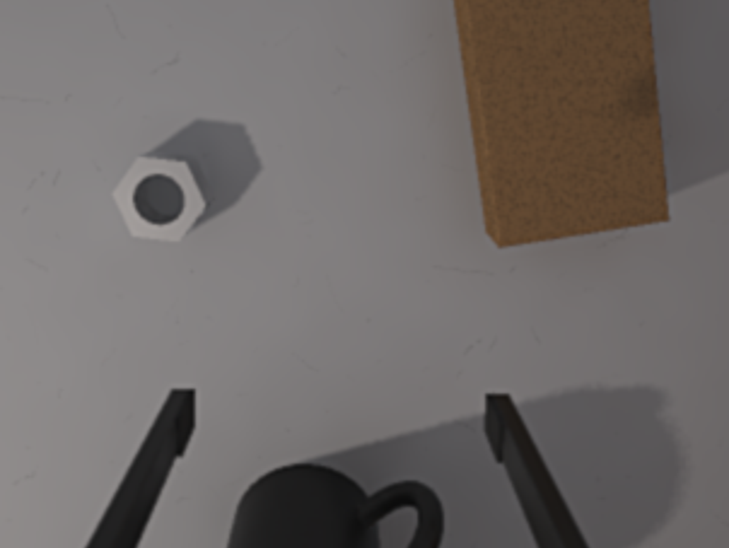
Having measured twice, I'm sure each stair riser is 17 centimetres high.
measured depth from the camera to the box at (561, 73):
24 centimetres.
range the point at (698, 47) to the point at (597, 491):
19 centimetres.
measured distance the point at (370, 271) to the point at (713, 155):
15 centimetres.
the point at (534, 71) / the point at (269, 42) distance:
10 centimetres.
